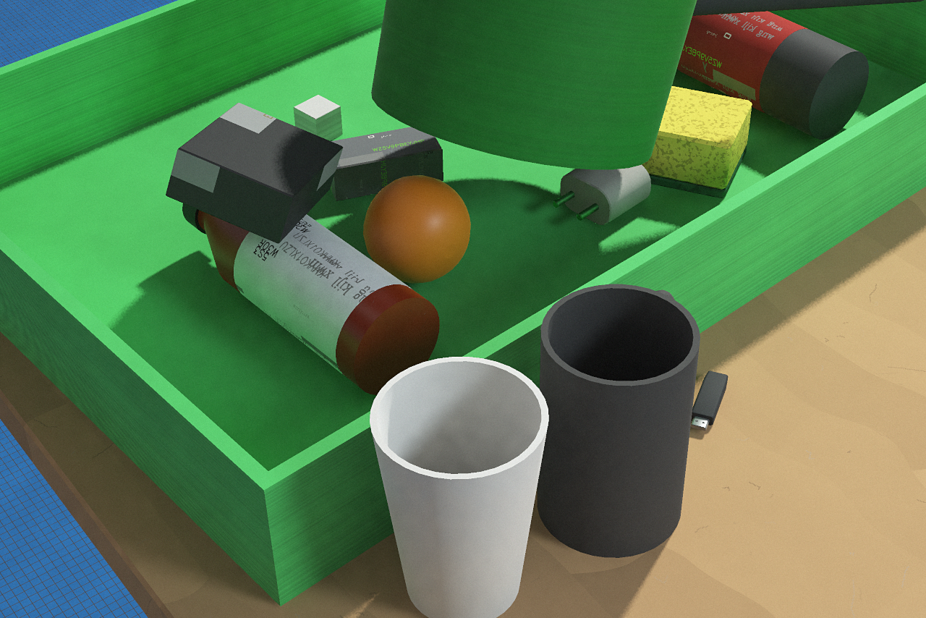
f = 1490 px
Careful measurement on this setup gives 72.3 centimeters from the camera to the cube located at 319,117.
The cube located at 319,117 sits 72.3 centimeters from the camera.
